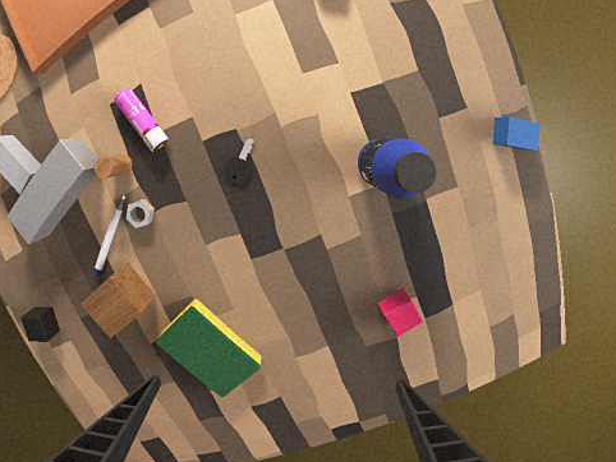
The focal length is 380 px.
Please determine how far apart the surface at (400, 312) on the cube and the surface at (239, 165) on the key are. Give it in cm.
approximately 22.2 cm

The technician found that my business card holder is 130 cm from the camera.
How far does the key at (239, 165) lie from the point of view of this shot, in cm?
approximately 36.6 cm

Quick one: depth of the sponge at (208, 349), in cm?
approximately 39 cm

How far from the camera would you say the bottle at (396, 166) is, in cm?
approximately 26.7 cm

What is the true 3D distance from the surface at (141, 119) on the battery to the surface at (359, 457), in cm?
approximately 140.8 cm

